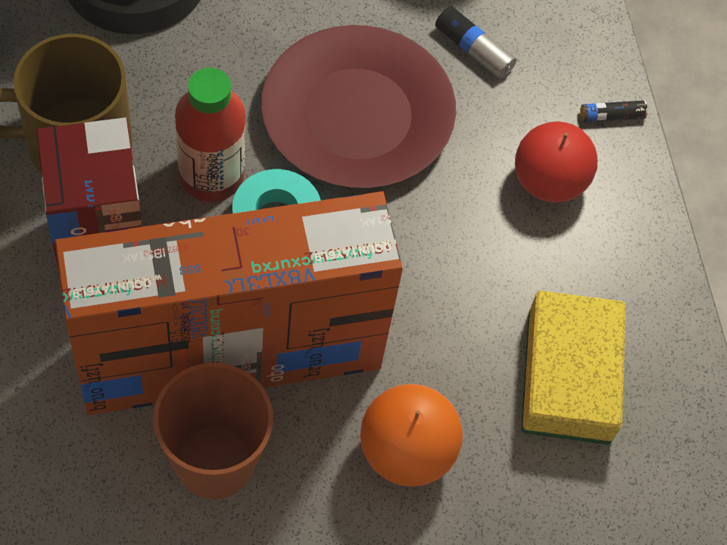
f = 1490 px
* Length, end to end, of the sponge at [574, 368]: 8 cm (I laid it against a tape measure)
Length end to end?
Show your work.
True span ~ 8.0 cm (your figure)
There's nothing to calculate: the length is 8.0 cm.
